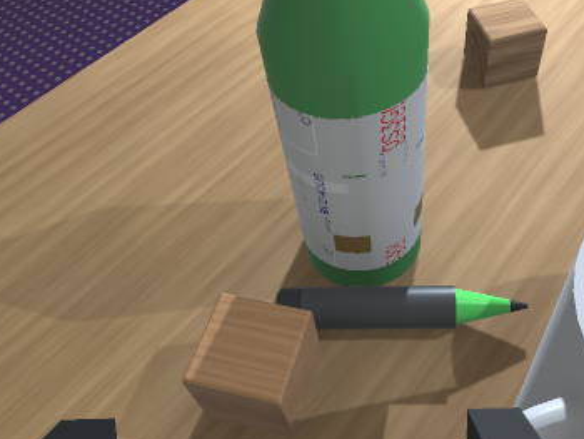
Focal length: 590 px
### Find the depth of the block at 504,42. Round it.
31 cm

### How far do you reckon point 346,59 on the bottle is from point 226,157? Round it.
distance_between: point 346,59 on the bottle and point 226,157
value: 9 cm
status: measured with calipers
9 cm

